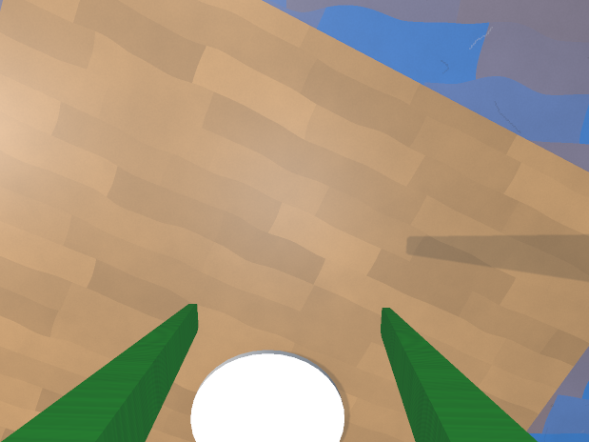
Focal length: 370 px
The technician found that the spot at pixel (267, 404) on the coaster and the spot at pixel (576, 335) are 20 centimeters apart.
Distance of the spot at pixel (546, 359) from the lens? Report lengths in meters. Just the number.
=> 0.241
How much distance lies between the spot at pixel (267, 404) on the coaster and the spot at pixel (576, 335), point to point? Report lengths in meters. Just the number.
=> 0.2
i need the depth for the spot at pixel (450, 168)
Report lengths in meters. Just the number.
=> 0.209
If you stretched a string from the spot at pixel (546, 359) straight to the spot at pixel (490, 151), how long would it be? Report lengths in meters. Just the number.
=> 0.142
